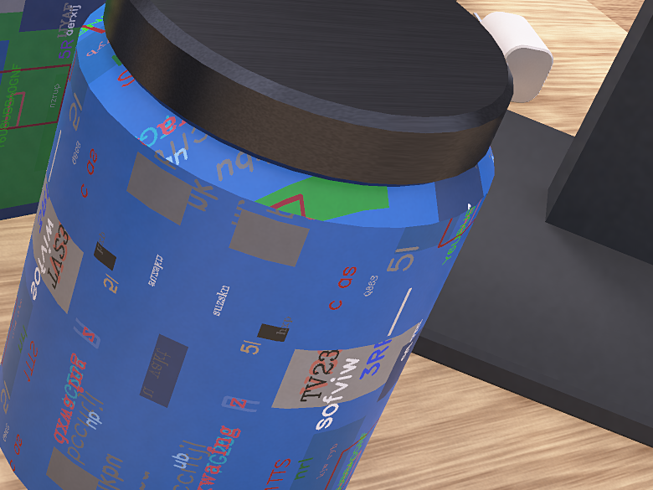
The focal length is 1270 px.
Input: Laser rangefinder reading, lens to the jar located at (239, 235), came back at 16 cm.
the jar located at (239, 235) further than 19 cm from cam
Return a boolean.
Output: False
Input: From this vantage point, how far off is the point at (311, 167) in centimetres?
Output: 15.7 cm.
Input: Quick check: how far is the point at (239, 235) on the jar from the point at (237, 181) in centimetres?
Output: 0.7 cm.
